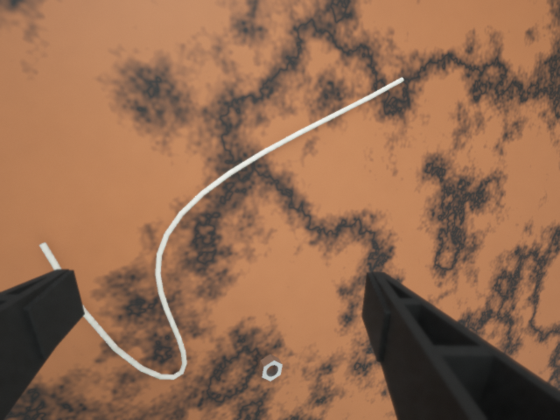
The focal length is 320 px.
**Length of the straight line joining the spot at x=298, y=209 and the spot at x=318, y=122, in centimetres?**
It comes to 6.5 centimeters.

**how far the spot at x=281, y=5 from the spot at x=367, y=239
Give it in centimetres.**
Straight line: 18.5 centimeters.

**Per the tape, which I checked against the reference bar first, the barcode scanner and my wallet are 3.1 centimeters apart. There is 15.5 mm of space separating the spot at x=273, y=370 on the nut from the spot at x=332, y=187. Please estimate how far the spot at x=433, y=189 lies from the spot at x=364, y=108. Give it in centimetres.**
roughly 10.6 centimeters

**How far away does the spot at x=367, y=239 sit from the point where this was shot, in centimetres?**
About 27.5 centimeters.

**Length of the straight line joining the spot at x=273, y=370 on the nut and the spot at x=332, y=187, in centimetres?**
I think there's been a mix-up: it looks like 15.5 centimeters, not 15.5 mm.

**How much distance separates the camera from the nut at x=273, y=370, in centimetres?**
The camera is 26.2 centimeters from the nut at x=273, y=370.

